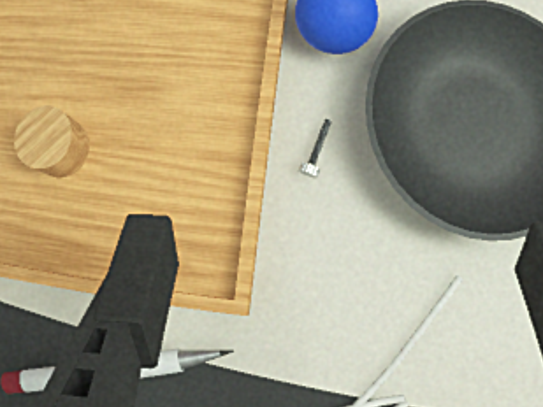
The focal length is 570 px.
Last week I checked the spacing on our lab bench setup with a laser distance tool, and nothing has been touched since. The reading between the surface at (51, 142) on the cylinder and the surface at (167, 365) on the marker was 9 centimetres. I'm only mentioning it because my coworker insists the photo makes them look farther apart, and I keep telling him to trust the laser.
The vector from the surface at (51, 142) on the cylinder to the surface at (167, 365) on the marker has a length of 9 centimetres.
